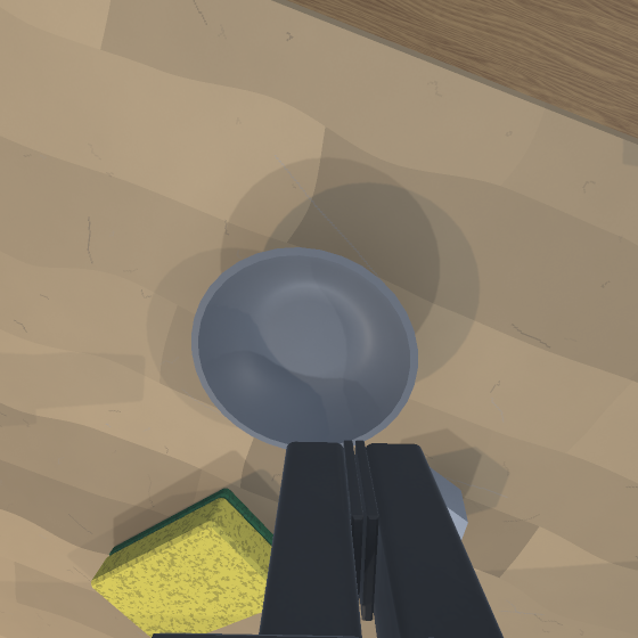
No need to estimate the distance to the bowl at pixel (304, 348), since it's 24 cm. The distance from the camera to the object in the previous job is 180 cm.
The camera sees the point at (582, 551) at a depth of 28 cm.
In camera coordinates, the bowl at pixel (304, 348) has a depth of 24 cm.
